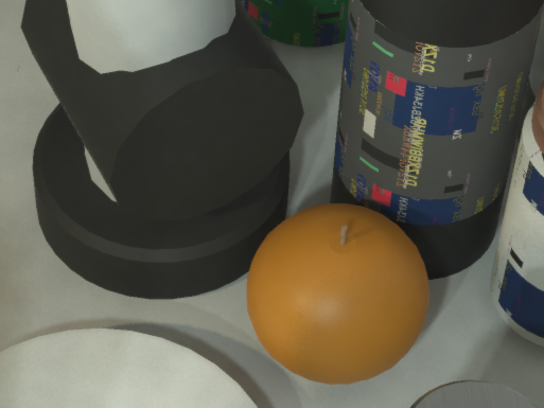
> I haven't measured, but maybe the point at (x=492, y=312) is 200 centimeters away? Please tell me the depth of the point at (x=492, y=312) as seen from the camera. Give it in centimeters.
roughly 85 cm
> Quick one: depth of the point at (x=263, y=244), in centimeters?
roughly 80.3 cm
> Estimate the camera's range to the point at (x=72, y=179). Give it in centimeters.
roughly 84.3 cm
